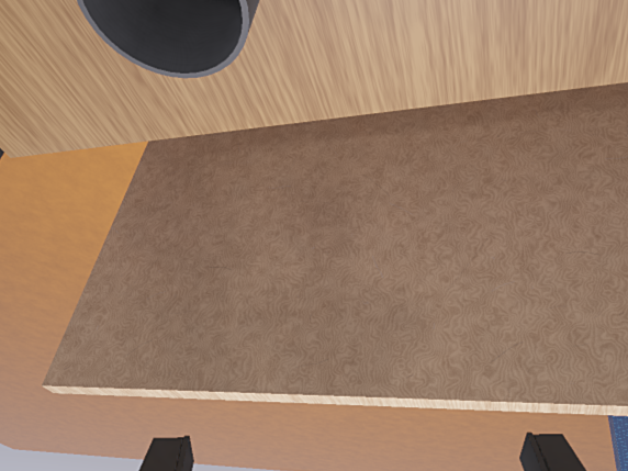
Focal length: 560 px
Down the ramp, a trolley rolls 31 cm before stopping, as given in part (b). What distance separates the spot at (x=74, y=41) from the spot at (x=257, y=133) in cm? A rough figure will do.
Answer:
32
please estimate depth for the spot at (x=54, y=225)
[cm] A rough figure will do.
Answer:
194
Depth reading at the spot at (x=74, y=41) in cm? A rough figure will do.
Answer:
41
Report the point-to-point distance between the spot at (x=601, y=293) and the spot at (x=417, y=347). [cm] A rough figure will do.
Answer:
16
